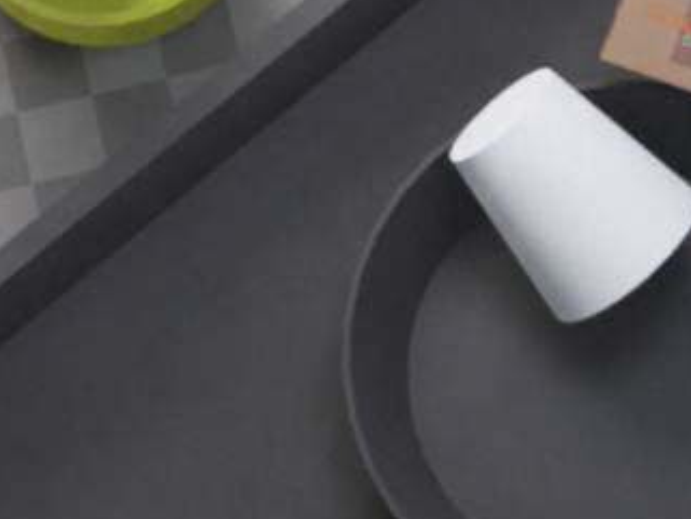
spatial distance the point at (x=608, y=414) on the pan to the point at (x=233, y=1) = 0.25m
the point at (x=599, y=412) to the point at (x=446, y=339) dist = 0.07m
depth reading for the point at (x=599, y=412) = 1.27m
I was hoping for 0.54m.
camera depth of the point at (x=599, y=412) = 1.27m
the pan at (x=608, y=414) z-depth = 1.27m
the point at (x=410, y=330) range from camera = 1.28m
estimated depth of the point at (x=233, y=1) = 1.33m
